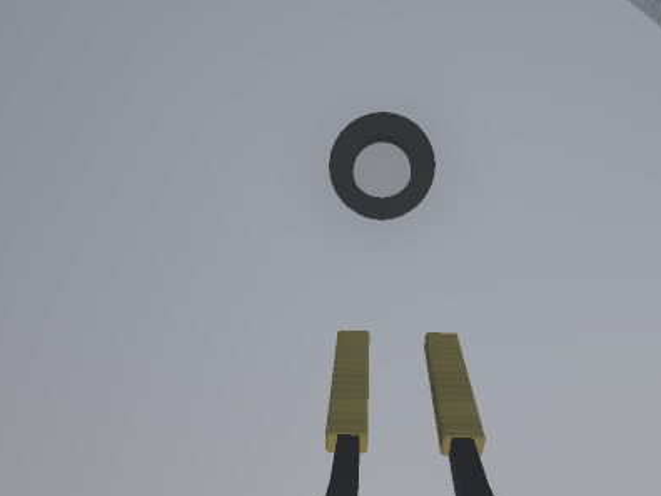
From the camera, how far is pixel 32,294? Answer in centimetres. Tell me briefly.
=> The range from the camera to pixel 32,294 is 25.7 centimeters.
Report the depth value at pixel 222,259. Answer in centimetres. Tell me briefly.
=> The camera depth at pixel 222,259 is 24.1 centimeters.
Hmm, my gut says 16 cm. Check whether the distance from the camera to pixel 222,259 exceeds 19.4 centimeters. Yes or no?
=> yes
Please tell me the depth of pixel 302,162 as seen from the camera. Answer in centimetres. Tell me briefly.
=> The camera is separated from pixel 302,162 by 23.2 centimeters.
